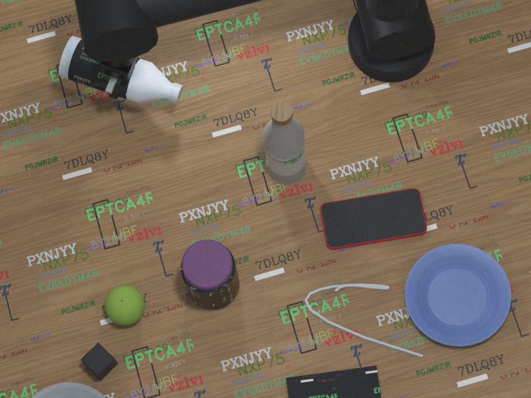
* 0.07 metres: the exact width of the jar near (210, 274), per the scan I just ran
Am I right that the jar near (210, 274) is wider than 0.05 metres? yes
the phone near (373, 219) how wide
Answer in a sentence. The width of the phone near (373, 219) is 0.07 metres.
